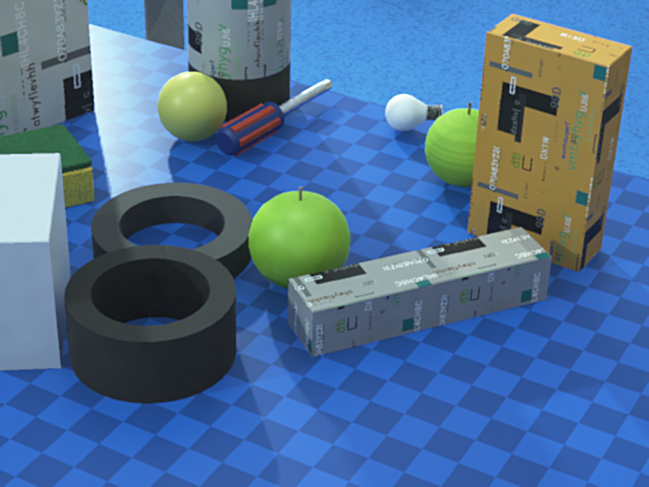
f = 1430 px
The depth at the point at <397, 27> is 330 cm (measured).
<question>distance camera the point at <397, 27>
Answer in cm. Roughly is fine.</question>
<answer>330</answer>
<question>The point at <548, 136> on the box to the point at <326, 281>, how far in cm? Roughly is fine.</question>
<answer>19</answer>
